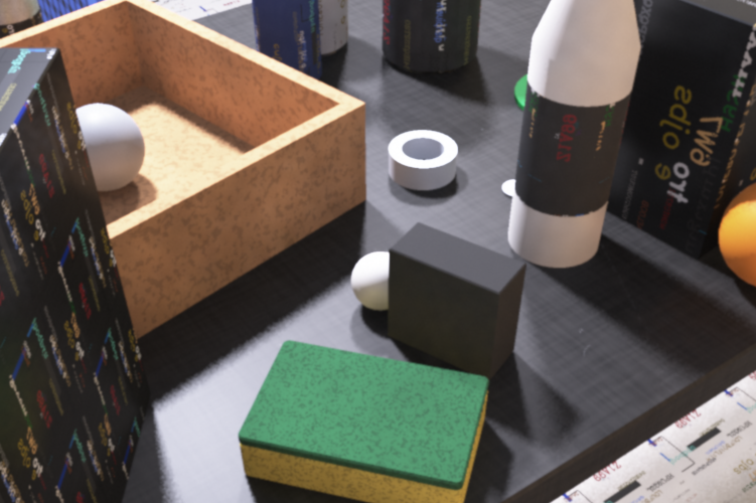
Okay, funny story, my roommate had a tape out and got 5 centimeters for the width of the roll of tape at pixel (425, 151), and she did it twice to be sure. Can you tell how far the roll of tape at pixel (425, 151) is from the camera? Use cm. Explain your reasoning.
Physical size = 5.0 cm (your figure)
Opposite edges: (389, 160), (456, 160)
Size in pixels = 456 - 389 = 67 px
Focal length ≈ 900 px
Depth = focal length * physical size / size in pixels = 900 * 5.0 / 67 = 67.2 cm
